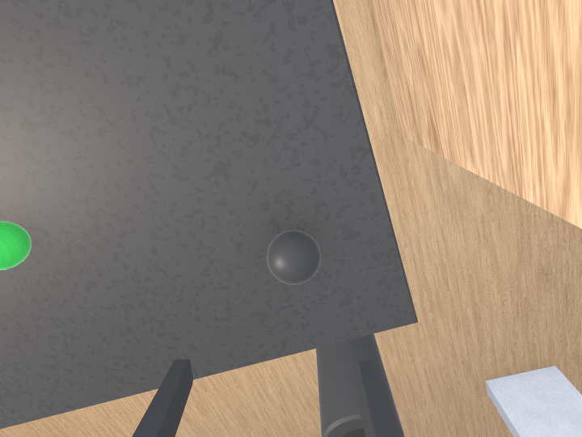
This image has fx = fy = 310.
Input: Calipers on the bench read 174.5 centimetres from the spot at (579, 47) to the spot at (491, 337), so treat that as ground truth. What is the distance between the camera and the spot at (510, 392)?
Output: It's 172.5 centimetres away.
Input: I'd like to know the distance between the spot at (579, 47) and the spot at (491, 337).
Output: Using the given value, 174.5 centimetres.
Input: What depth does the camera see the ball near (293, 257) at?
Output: Depth: 30.4 centimetres.
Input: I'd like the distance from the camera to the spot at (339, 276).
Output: 37.5 centimetres.
